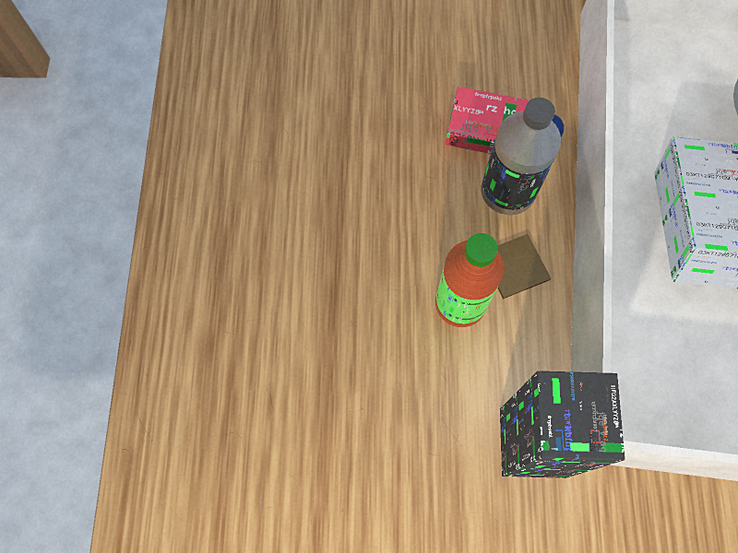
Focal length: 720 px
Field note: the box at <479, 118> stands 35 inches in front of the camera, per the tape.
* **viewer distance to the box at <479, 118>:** 35 inches.
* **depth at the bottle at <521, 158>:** 29.7 inches.
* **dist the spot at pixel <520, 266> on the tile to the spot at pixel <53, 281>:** 51.8 inches.
